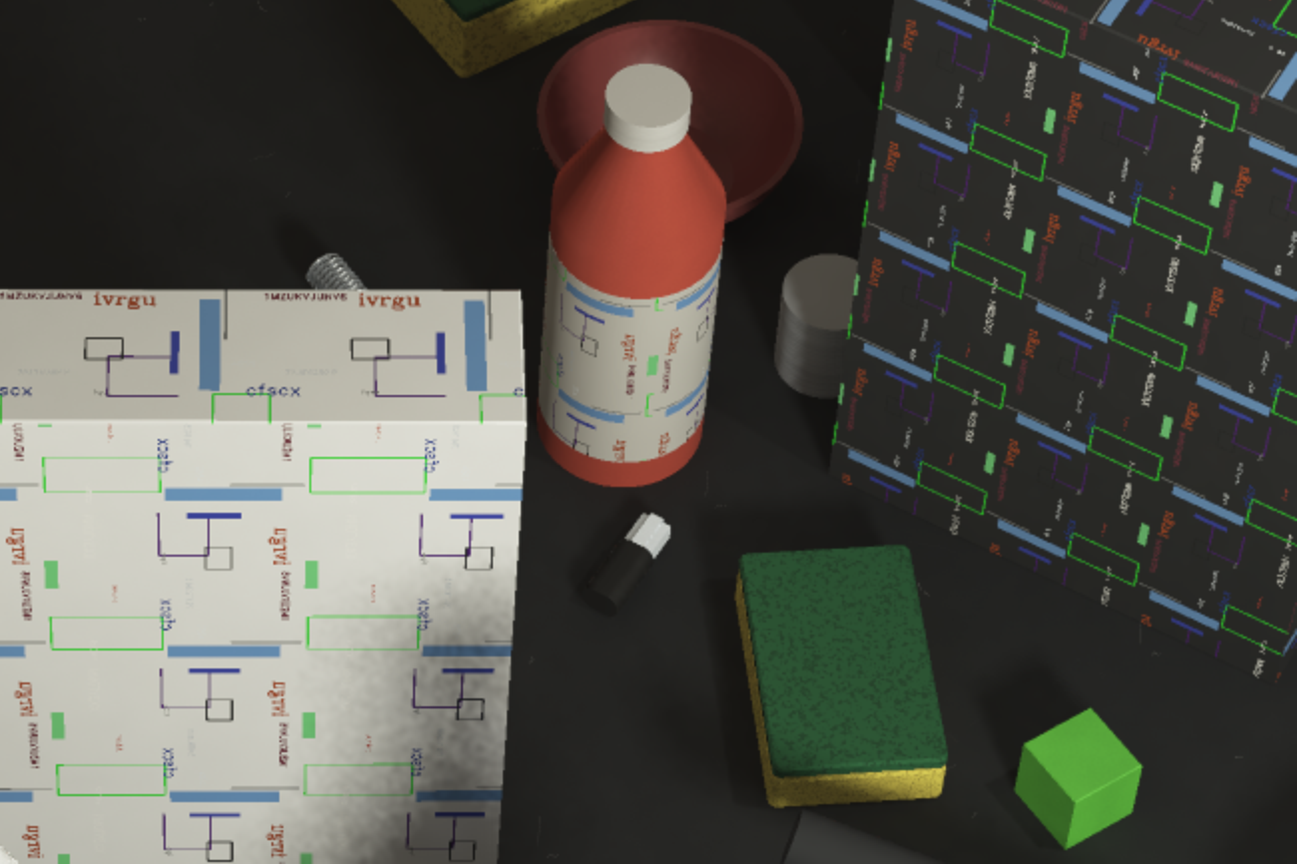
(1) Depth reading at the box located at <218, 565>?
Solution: The box located at <218, 565> sits 5.5 ft from the camera.
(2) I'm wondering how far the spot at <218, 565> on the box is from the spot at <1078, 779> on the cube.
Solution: As the crow flies, the spot at <1078, 779> on the cube to the spot at <218, 565> on the box is 1.2 ft.
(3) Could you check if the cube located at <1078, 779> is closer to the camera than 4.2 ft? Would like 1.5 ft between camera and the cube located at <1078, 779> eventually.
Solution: no
